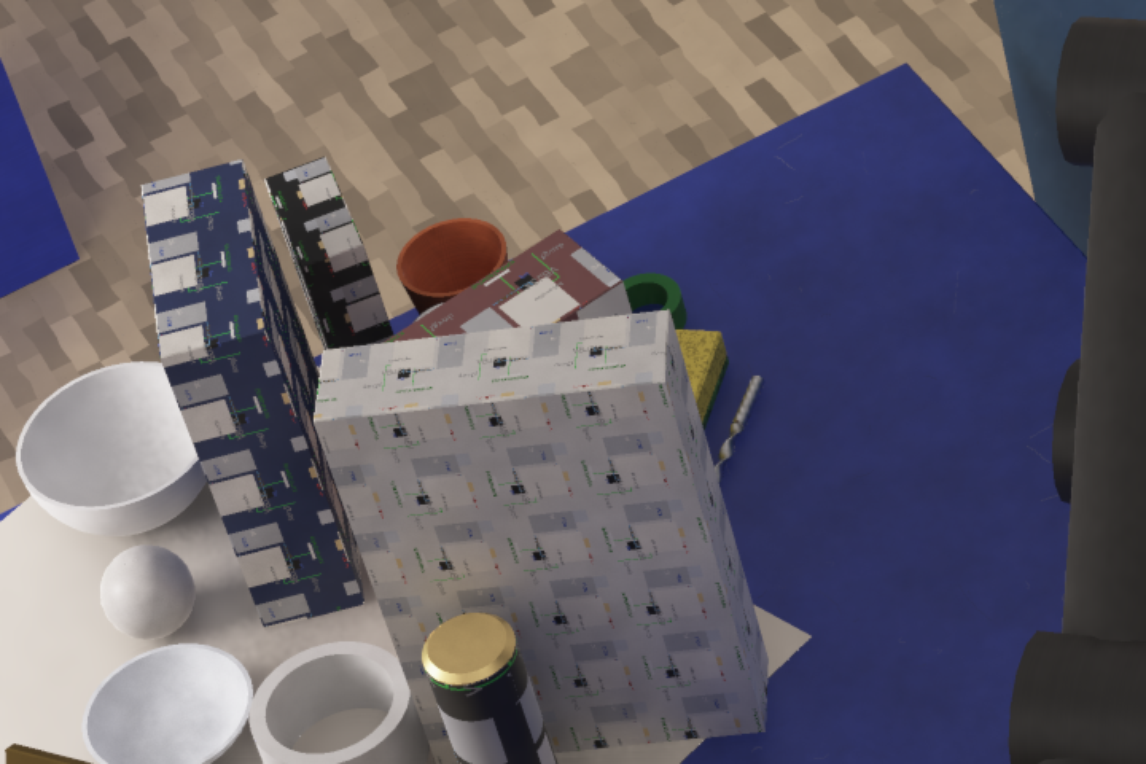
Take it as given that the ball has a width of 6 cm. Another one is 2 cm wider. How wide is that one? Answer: 8 cm.
